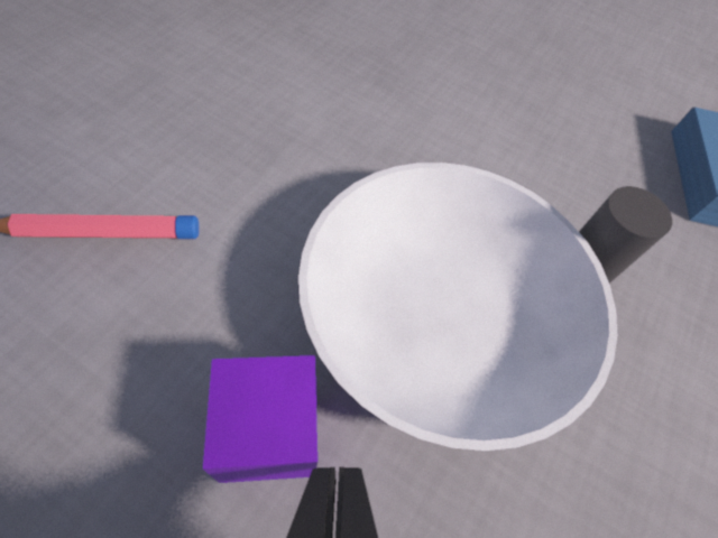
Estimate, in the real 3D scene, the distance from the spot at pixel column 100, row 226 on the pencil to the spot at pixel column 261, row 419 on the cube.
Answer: About 116 mm.
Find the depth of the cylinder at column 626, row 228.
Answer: About 188 mm.
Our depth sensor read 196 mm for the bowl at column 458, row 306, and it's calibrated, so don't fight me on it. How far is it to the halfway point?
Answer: 98 mm.
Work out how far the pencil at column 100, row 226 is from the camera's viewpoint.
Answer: About 191 mm.
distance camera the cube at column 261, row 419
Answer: About 138 mm.
